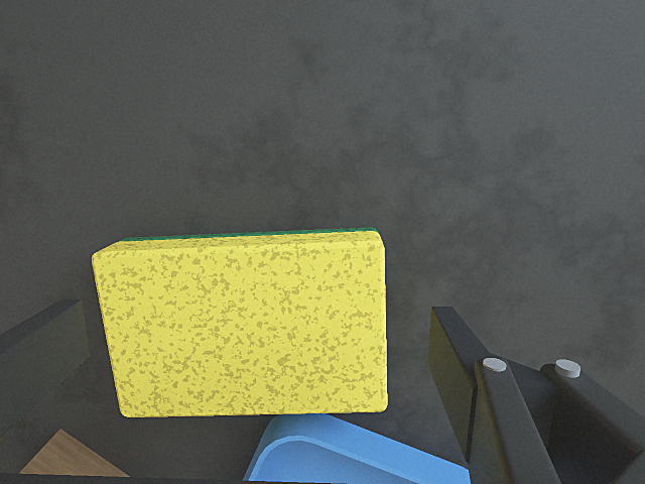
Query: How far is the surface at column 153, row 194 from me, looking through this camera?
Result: about 188 millimeters
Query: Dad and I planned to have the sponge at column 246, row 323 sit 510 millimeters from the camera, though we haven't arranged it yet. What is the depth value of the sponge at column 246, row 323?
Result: about 173 millimeters
